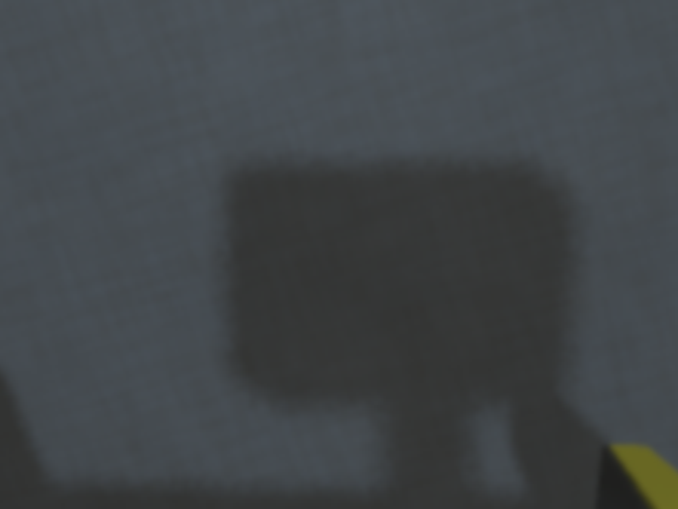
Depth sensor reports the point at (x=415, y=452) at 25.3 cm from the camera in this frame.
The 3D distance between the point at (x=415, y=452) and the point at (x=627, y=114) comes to 7.5 cm.
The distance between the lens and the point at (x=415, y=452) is 25.3 cm.
